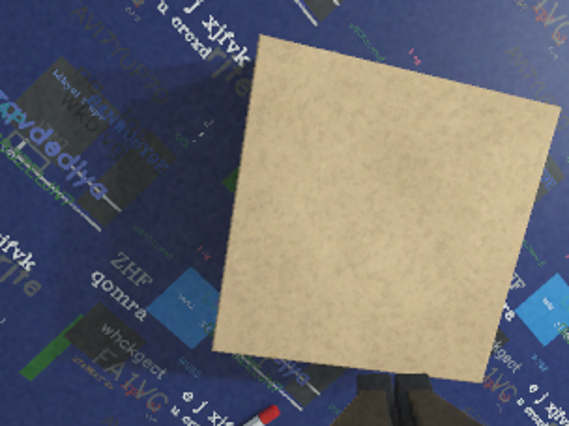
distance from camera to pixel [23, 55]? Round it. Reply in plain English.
The depth of pixel [23, 55] is 29 cm.
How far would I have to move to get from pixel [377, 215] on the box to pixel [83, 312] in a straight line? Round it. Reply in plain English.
Straight-line distance, pixel [377, 215] on the box to pixel [83, 312]: 19 cm.
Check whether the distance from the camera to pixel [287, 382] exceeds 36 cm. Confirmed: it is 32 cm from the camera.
Nope
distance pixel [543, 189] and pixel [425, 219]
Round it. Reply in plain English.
The straight-line distance between pixel [543, 189] and pixel [425, 219] is 12 cm.
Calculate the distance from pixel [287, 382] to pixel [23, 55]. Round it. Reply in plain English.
The segment joining pixel [287, 382] and pixel [23, 55] has a length of 24 cm.
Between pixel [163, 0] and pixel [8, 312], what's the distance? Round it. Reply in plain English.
The Euclidean distance from pixel [163, 0] to pixel [8, 312] measures 20 cm.
